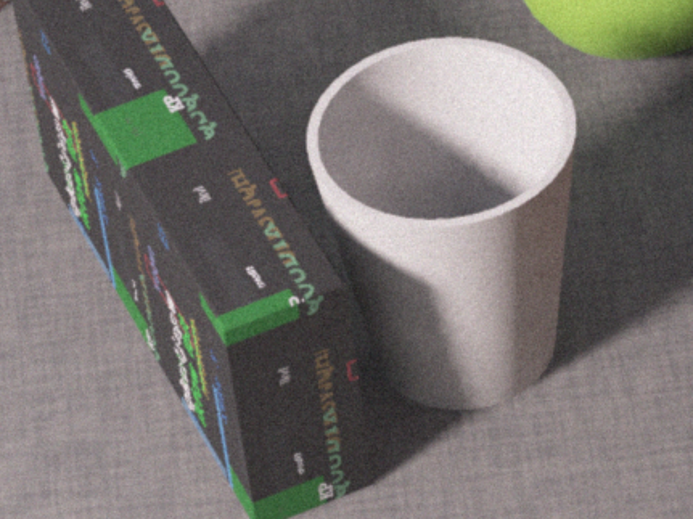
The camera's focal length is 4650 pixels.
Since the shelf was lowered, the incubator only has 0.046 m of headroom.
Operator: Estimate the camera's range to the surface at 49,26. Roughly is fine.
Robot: 1.4 m.
